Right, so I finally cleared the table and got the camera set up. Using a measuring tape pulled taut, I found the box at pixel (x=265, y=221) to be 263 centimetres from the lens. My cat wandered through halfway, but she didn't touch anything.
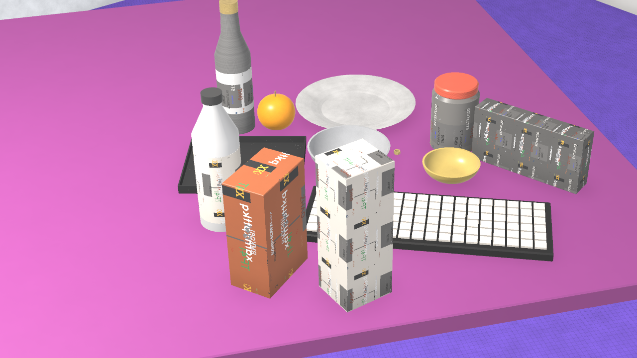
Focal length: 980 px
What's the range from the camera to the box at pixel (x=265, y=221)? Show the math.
Depth ≈ 263.0 cm (your figure)
So the depth is 263.0 cm.
